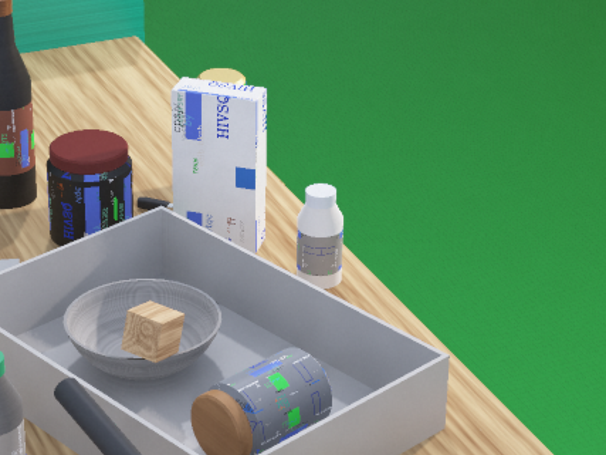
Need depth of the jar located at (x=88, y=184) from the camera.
1.83 m.

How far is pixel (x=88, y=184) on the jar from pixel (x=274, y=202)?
0.24 m.

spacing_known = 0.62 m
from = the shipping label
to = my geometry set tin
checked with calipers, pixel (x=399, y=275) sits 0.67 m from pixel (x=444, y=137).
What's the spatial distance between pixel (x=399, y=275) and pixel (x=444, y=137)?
0.67 m.

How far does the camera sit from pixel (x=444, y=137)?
4.25 m.

